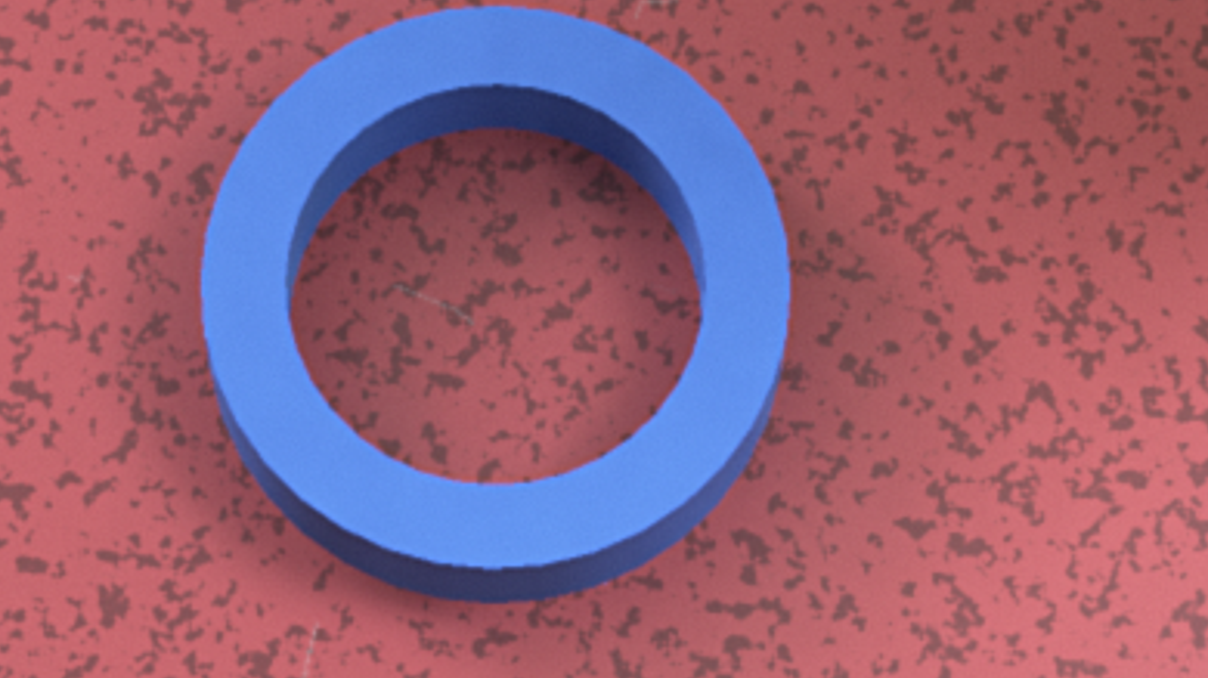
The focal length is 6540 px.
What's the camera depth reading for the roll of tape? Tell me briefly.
119.8 cm, roughly.

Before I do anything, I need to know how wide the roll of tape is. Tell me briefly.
Somewhere near 10.6 cm.

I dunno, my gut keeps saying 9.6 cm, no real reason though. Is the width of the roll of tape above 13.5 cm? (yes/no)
No.

